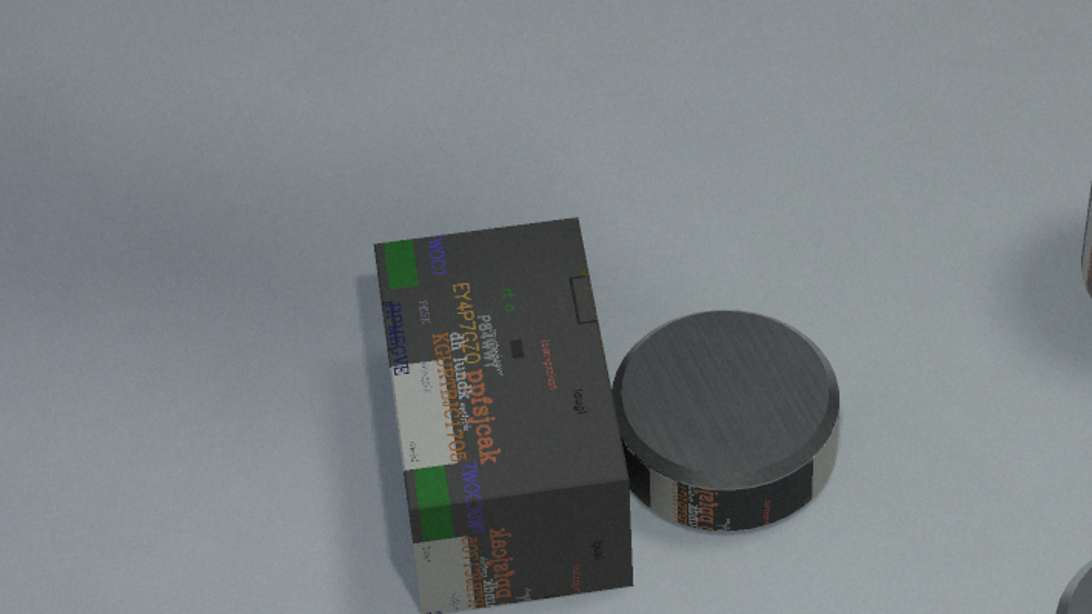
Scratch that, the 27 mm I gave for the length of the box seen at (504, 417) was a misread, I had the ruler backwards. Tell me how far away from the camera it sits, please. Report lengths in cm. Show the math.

Actual size ≈ 14.0 cm
Endpoints: (483, 229), (532, 598)
Size in pixels = √((532 - 483)² + (598 - 229)²) = 372 px
Focal length ≈ 2960 px
Distance = focal length · actual size / size in pixels = 2960 · 14.0 / 372 = 111.4 cm
